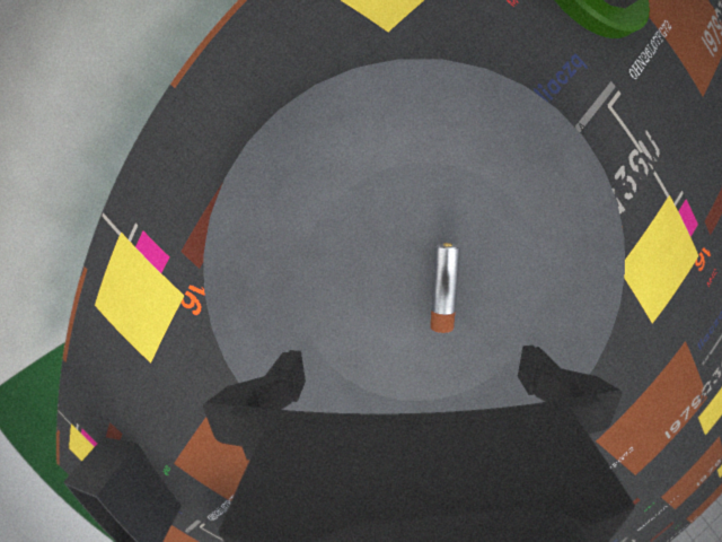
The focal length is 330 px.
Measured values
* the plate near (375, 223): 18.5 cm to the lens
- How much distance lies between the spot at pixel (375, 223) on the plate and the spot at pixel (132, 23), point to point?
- 36.1 cm
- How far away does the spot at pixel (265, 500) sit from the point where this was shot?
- 6.4 cm
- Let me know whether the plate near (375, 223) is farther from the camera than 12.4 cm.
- yes
